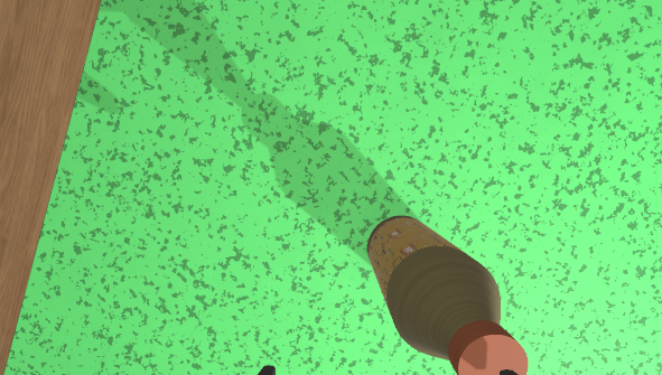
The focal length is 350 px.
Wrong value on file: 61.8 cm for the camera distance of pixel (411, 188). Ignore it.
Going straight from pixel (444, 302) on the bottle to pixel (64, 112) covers 125.5 cm.
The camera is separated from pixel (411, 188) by 34.1 cm.
